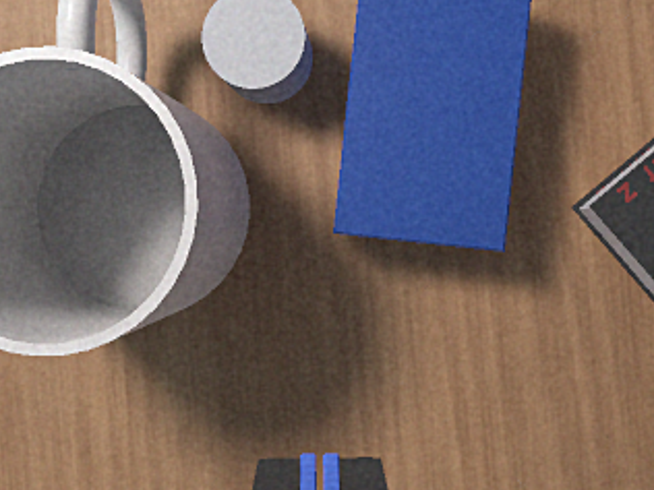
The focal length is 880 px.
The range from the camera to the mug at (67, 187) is 30.9 centimetres.
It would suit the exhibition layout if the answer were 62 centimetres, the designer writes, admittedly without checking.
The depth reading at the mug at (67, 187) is 30.9 centimetres.
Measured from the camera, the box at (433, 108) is 27.2 centimetres away.
